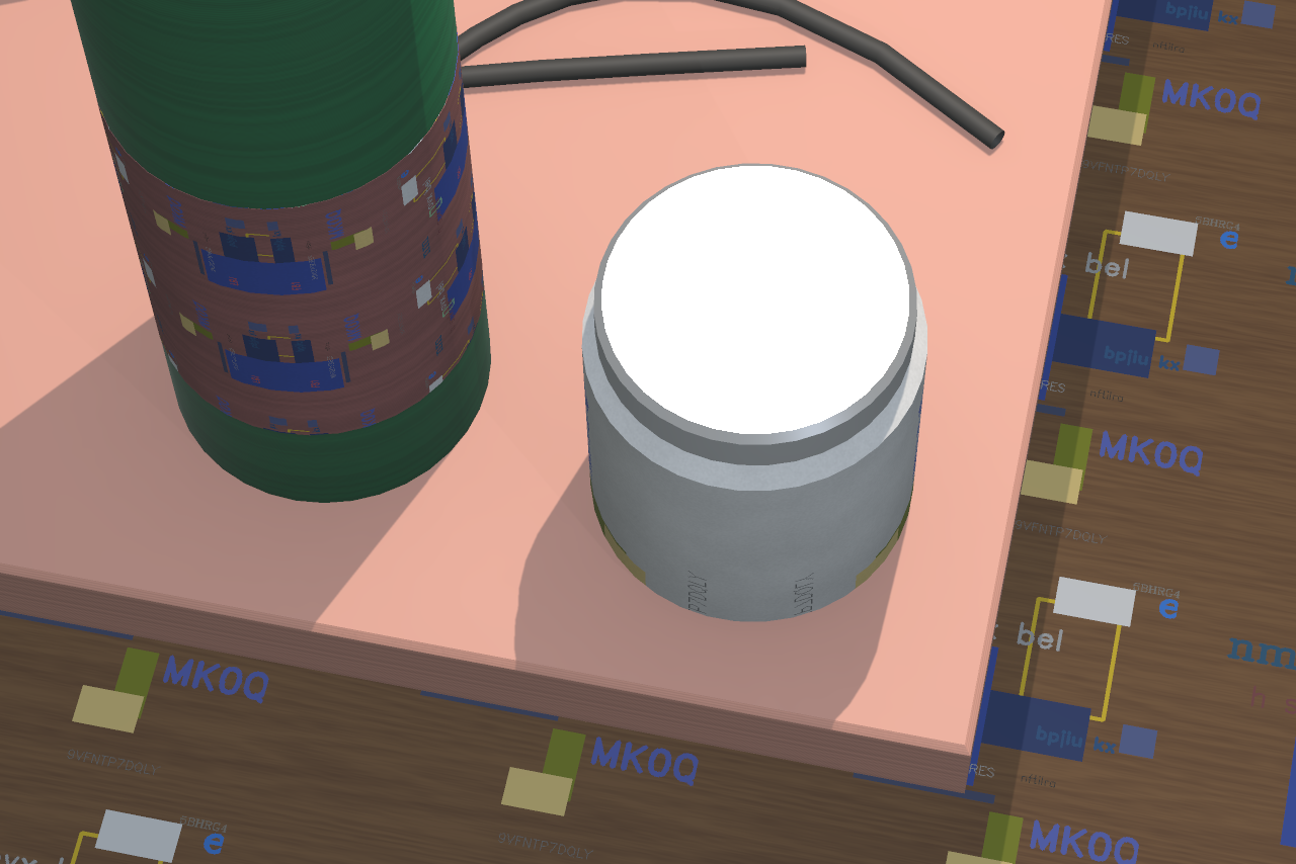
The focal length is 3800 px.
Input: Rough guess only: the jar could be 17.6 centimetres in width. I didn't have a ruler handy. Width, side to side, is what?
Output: That'd be about 8.4 centimetres.
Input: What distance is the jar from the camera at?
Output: It's about 92.6 centimetres away.
